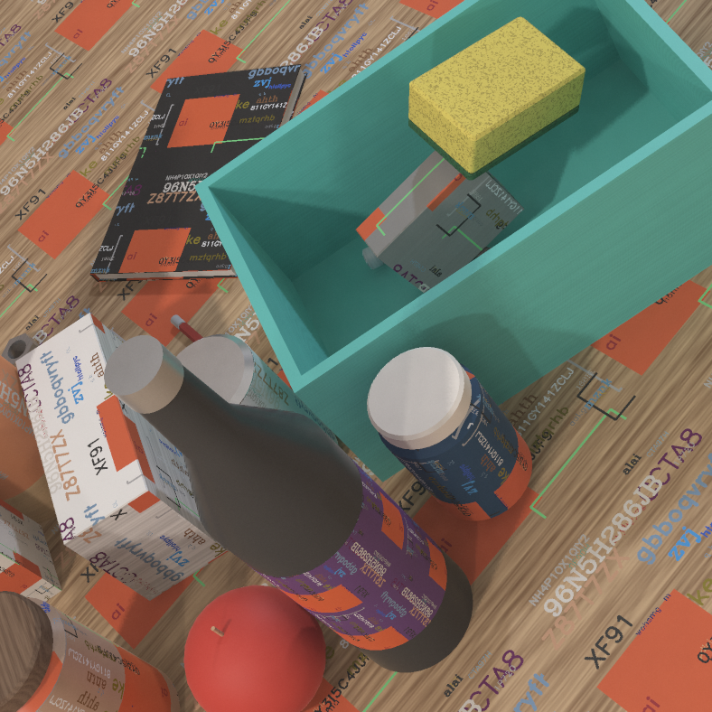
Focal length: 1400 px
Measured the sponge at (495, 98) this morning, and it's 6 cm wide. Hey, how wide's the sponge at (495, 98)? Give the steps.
Real size = 6.0 cm (given)
No estimate is needed, so the answer is 6.0 cm.
